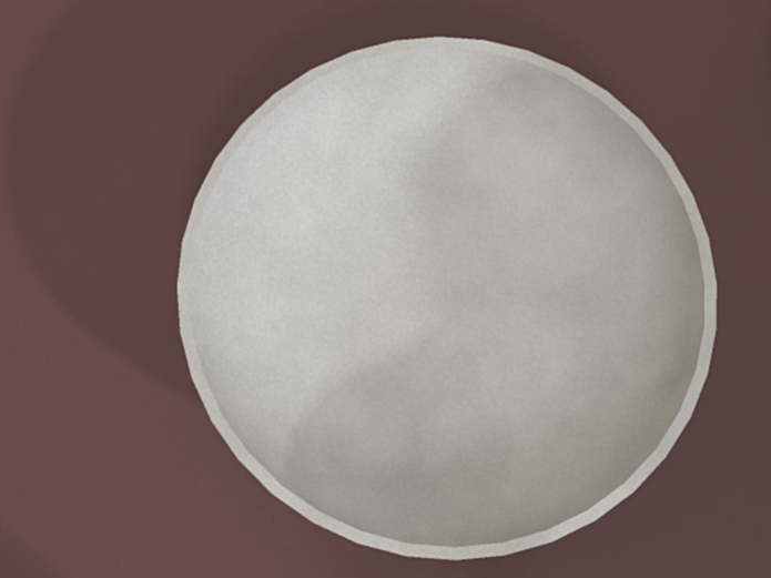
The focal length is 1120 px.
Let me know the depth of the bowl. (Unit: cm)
31.7 cm

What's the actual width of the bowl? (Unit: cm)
13.7 cm

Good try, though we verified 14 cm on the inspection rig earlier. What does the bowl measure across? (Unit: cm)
14 cm

